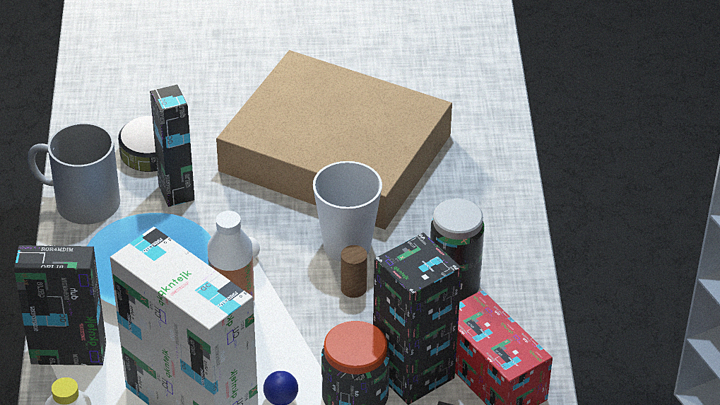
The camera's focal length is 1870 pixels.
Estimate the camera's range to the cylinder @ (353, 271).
Approximately 2.37 m
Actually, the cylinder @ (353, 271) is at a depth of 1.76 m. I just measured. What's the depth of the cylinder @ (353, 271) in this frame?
1.76 m
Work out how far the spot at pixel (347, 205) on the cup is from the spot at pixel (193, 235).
Approximately 0.15 m
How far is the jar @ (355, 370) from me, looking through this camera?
Approximately 1.63 m
